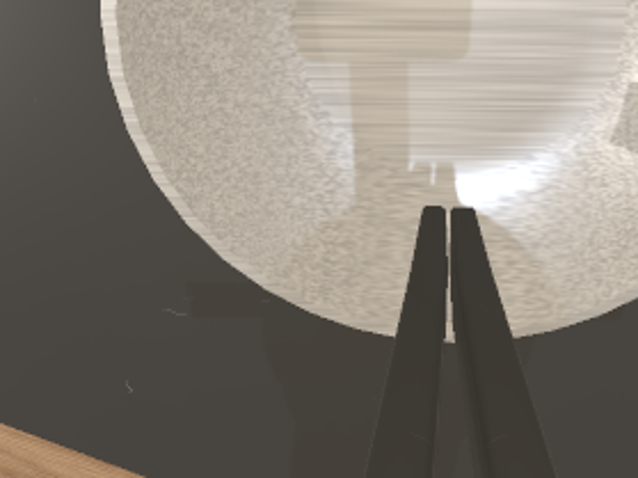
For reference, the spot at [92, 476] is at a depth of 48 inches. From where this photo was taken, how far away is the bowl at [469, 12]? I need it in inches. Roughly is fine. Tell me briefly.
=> Seen from the camera, the bowl at [469, 12] lies at a depth of 5 inches.
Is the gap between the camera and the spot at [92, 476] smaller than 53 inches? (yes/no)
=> Yes.
